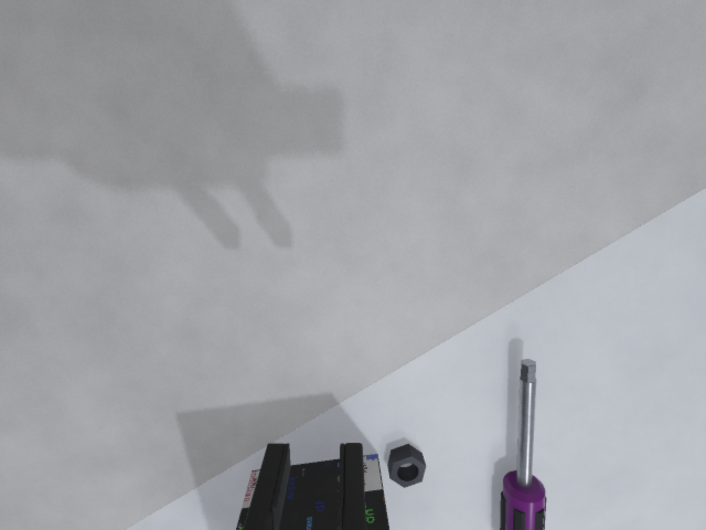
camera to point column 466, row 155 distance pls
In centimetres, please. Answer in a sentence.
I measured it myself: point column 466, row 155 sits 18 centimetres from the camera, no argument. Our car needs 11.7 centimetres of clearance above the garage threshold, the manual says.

I'll go with the given 18 centimetres.

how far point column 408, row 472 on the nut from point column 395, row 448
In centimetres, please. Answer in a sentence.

I get 1.7 centimetres.

